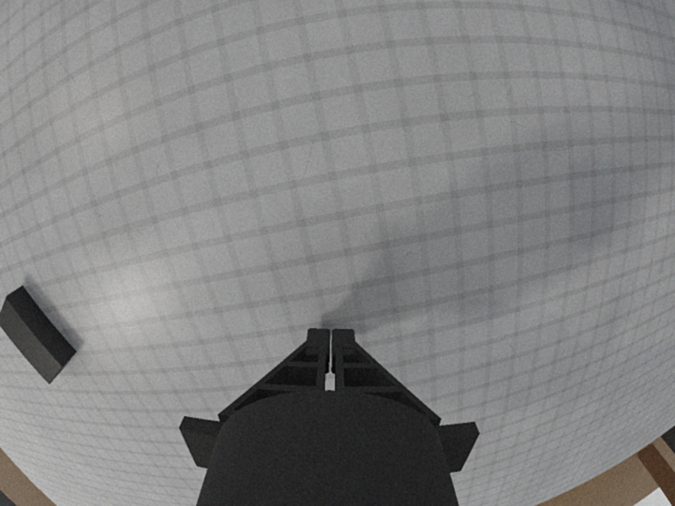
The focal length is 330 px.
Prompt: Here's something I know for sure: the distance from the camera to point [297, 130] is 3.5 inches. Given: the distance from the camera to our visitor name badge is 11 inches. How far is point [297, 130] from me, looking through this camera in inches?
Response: 3.5 inches

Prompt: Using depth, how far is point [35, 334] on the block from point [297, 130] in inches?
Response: about 5.5 inches

